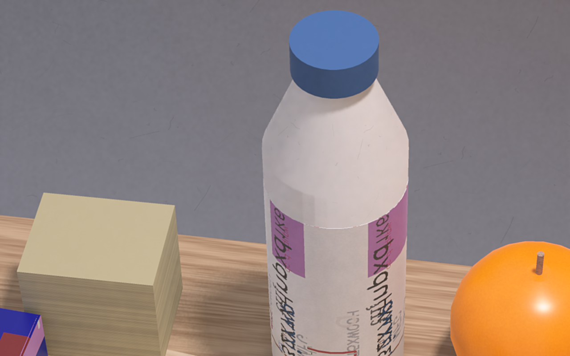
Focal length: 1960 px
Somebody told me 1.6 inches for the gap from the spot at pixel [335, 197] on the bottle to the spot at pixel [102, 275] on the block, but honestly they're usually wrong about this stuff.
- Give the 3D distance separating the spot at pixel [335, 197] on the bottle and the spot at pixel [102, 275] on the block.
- Approx. 4.3 inches
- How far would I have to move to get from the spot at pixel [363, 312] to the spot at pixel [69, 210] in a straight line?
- Approx. 4.9 inches
